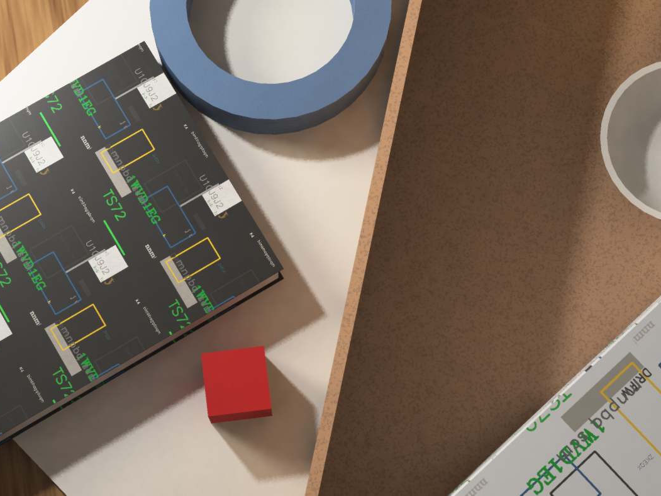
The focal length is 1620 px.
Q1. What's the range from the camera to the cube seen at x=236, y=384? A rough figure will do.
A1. 27 inches

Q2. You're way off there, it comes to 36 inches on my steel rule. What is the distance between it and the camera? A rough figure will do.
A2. 36 inches

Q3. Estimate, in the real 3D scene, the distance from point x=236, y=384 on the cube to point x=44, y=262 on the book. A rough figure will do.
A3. 5 inches

